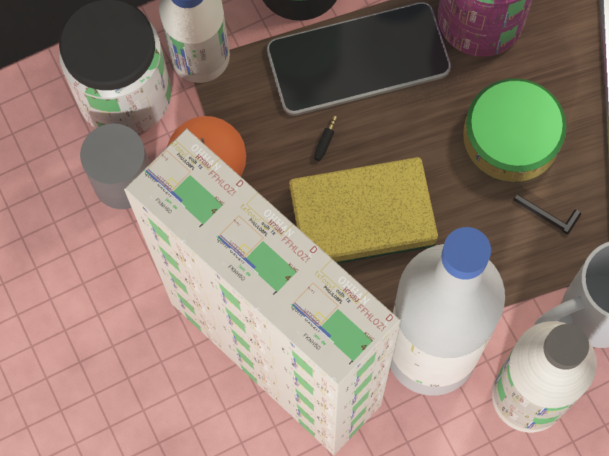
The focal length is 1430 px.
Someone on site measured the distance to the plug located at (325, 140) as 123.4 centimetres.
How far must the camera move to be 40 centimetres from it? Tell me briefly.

That would be 83.4 centimetres.

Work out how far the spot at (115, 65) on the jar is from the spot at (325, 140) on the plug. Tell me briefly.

I get 19.9 centimetres.

